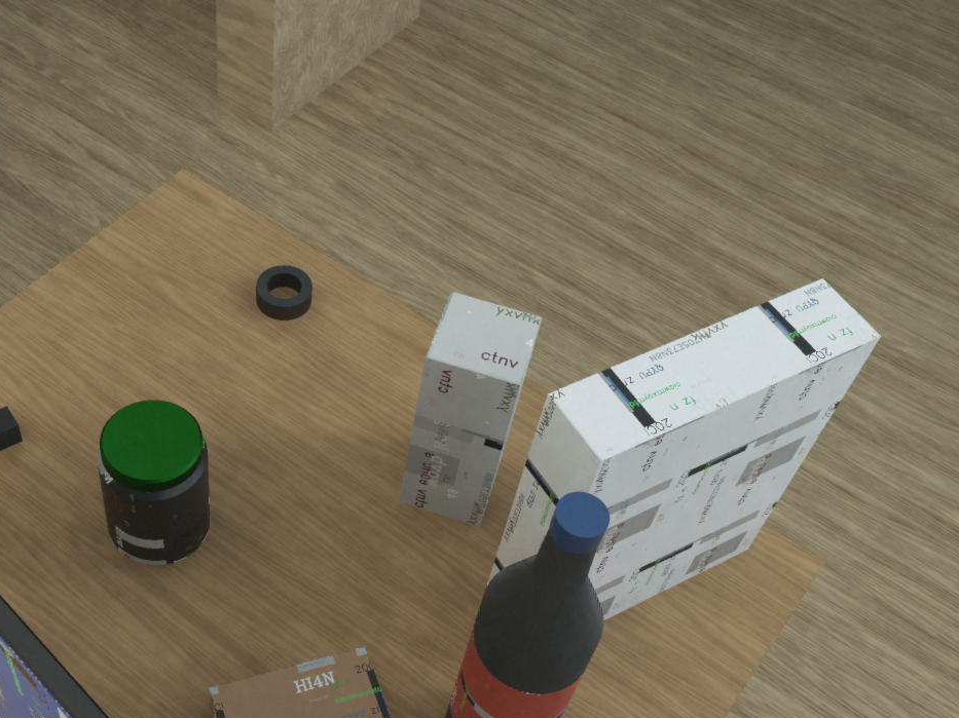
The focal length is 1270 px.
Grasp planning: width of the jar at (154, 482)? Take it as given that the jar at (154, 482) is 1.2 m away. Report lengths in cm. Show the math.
Depth ~ 120.0 cm (as stated)
Endpoints: (102, 487), (207, 477)
Span in the image = sqrt((207 - 102)**2 + (487 - 477)**2) = 105 px
Real span = depth * span in the image / focal length = 120.0 * 105 / 1270 = 9.9 cm
